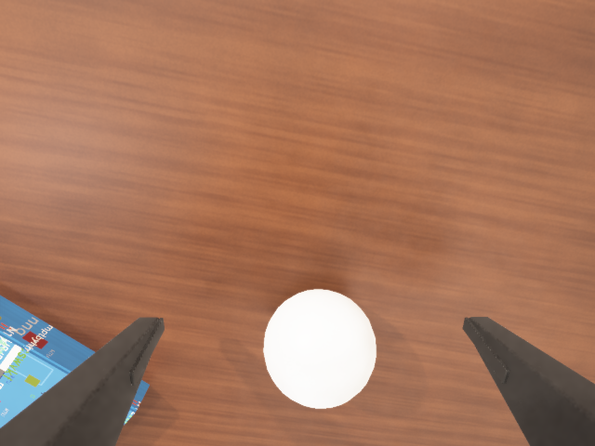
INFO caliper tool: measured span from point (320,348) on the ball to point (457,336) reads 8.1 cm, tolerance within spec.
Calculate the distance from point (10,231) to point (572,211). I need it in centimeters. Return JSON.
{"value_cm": 22.8}
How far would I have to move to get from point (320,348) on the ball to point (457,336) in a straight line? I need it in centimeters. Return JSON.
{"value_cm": 8.1}
